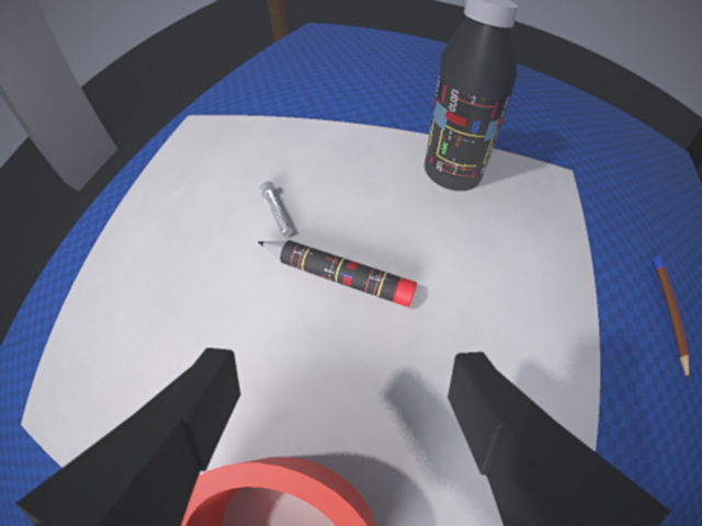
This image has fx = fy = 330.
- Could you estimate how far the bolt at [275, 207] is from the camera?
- Approximately 9 inches
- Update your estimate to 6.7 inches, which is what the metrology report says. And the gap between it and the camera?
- 6.7 inches
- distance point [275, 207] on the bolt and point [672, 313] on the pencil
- Approximately 9.9 inches
